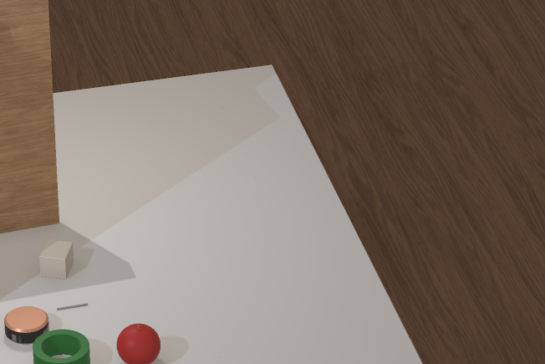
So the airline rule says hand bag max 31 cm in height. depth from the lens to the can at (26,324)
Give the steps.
True size ~ 8.3 cm
Edges: (4, 325), (48, 325)
Size in the image = 48 - 4 = 44 px
Focal length ~ 2620 px
Distance = focal length * true size / size in the image = 2620 * 8.3 / 44 = 494.2 cm
